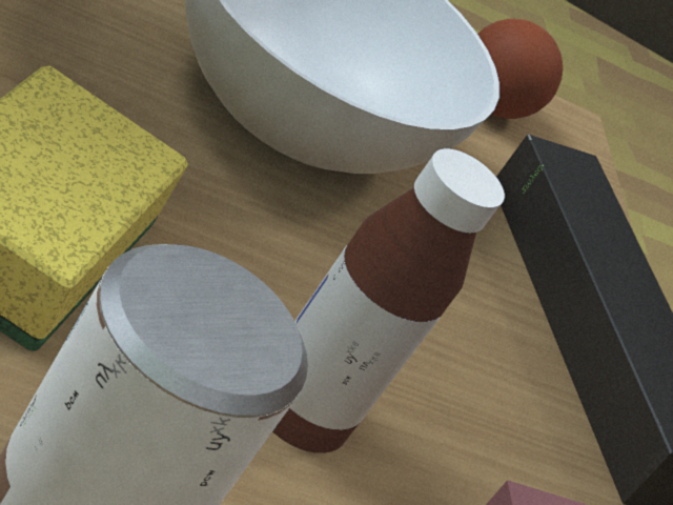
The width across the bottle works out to 4.4 cm.
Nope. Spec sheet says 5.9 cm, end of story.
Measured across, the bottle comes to 5.9 cm.
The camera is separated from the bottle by 77.5 cm.
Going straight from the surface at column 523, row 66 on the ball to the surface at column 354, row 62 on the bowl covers 13.3 cm.
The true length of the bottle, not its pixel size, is 18.3 cm.
